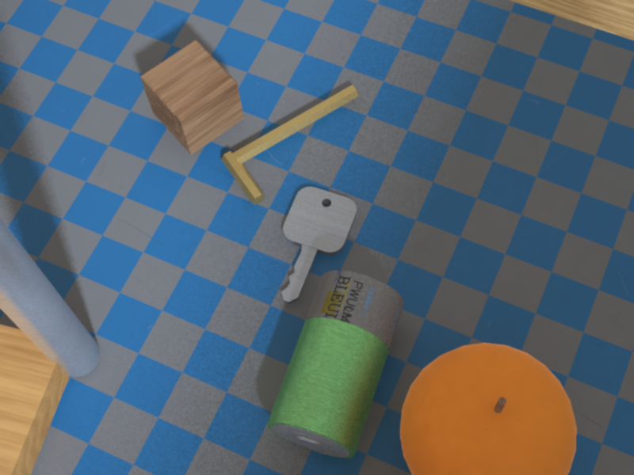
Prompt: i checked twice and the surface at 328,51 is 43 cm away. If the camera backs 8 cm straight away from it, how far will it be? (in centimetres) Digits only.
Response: 51

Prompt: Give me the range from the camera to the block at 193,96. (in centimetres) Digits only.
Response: 38.7

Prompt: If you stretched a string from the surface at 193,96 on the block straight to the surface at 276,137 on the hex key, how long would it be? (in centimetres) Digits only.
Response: 4.1

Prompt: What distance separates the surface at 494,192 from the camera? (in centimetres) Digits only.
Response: 39.6

